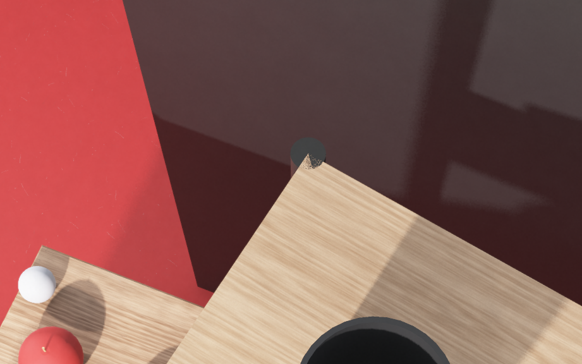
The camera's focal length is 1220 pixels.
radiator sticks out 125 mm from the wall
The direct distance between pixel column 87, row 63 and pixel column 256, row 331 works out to 1883 mm.
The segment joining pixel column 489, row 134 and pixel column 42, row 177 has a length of 1287 mm.
